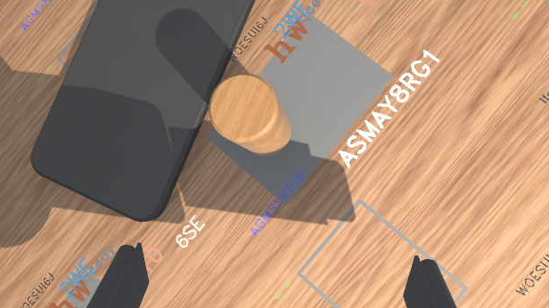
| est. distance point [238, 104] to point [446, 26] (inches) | 4.6 |
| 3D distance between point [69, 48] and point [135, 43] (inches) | 1.7 |
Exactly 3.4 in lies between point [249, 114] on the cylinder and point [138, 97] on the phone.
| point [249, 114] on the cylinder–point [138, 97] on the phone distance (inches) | 3.4 |
